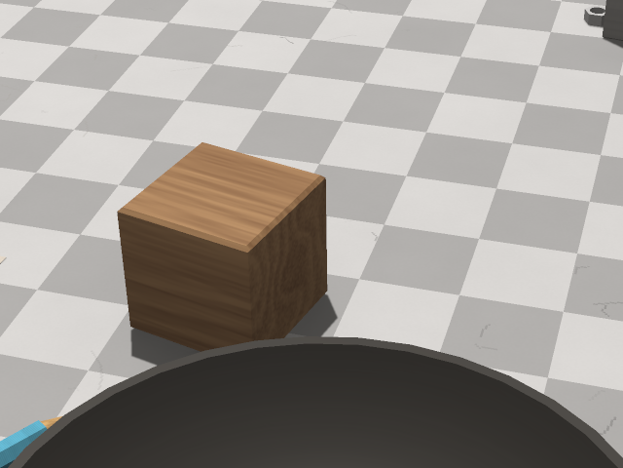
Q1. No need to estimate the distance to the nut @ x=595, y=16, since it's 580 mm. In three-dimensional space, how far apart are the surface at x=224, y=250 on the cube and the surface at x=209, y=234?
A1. around 6 mm

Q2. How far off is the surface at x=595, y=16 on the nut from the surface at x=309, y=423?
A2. around 296 mm

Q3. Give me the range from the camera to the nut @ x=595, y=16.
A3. 580 mm

